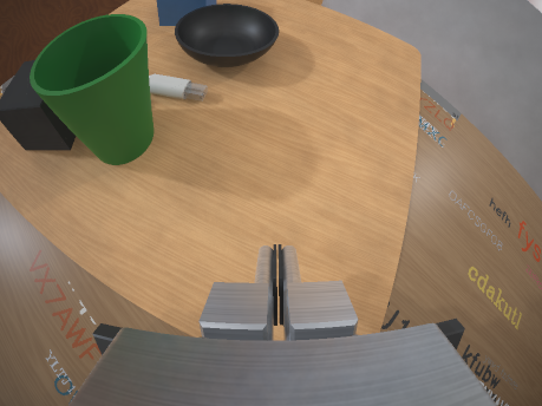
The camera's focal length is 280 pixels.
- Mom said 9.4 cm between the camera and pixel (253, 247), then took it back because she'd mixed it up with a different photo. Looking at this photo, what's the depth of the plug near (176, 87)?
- 19.1 cm.
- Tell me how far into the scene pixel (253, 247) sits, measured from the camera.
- 16.5 cm.
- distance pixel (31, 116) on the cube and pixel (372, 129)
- 26 cm.
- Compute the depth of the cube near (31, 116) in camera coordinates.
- 13.1 cm.
